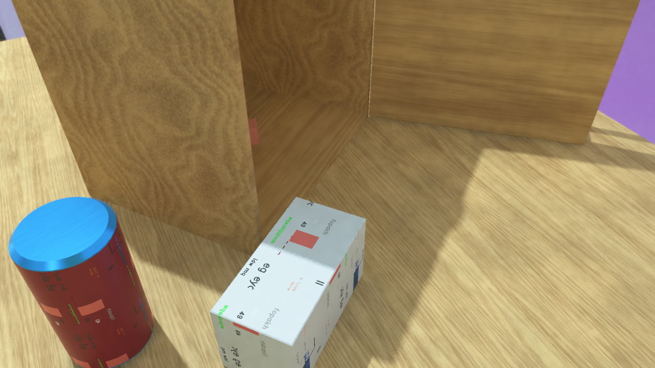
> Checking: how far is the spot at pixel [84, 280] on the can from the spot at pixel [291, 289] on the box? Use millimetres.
133 mm.
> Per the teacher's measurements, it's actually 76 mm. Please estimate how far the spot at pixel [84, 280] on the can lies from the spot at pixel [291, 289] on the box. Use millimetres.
76 mm.
